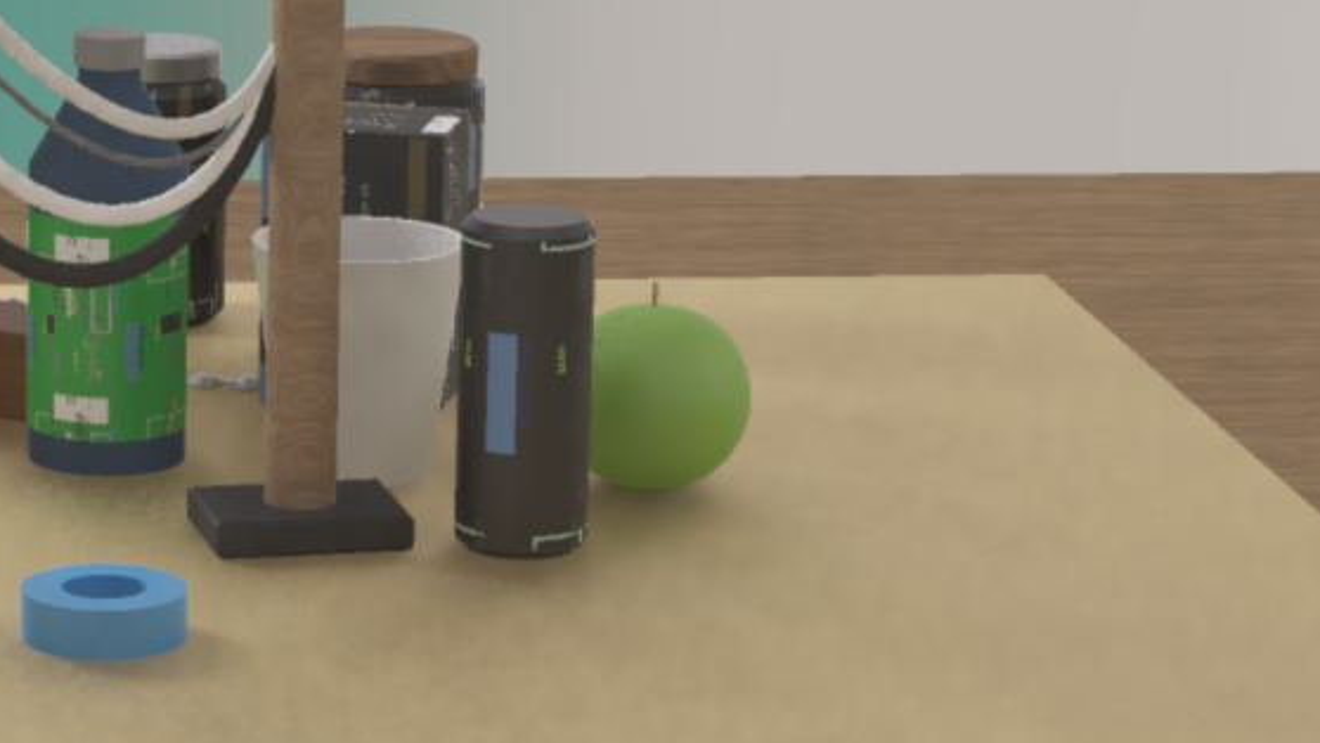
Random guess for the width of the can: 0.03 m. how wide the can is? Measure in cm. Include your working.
Depth: about 198.5 cm
Edges: (457, 380), (589, 383)
Apparent span = sqrt((589 - 457)^2 + (383 - 380)^2) = 132 px
Focal length: about 5070 px
True span = depth * apparent span / focal length = 198.5 * 132 / 5070 = 5.2 cm
